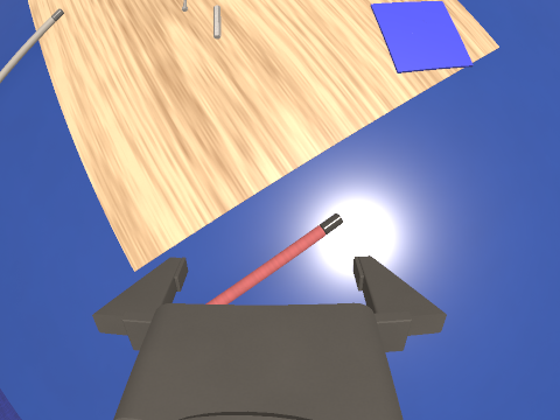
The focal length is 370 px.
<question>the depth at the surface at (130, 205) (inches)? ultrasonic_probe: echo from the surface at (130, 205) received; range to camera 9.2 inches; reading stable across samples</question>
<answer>9.2</answer>
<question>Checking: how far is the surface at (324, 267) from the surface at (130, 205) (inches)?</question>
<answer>5.3</answer>
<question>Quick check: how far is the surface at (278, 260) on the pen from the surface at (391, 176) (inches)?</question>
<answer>3.6</answer>
